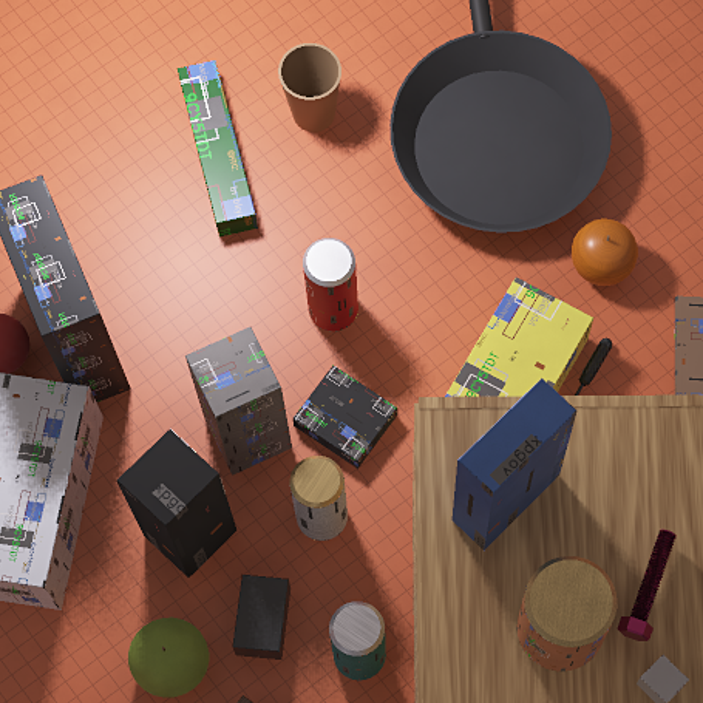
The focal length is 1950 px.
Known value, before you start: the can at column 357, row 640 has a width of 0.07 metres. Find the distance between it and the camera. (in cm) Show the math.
Physical span = 7.0 cm (from the question)
Edges: (331, 642), (384, 638)
Apparent span = sqrt((384 - 331)^2 + (642 - 638)^2) = 53 px
Distance from the camera = focal length * physical span / apparent span = 1950 * 7.0 / 53 = 257.5 cm
